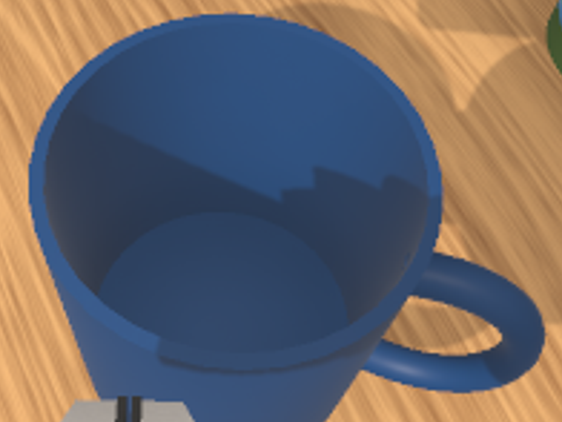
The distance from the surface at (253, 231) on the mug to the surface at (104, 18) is 10.5 centimeters.
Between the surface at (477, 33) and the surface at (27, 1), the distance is 17.3 centimeters.
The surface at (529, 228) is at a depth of 25.6 centimeters.
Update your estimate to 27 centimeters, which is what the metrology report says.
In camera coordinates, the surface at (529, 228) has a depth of 27 centimeters.
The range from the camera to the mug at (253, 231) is 25.2 centimeters.
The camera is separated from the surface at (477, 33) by 31.4 centimeters.
